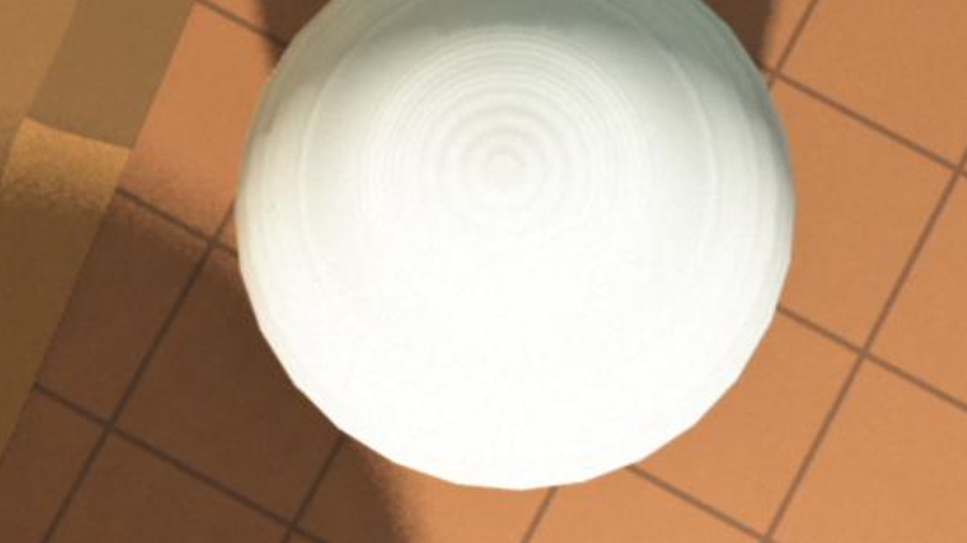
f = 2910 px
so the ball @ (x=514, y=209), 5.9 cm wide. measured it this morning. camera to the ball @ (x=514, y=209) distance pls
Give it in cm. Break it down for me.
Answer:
Physical size: about 5.9 cm (given)
Edges: (318, 405), (711, 13)
Size in the image = sqrt((711 - 318)^2 + (405 - 13)^2) = 555 px
Depth = focal length * physical size / size in the image = 2910 * 5.9 / 555 = 30.9 cm
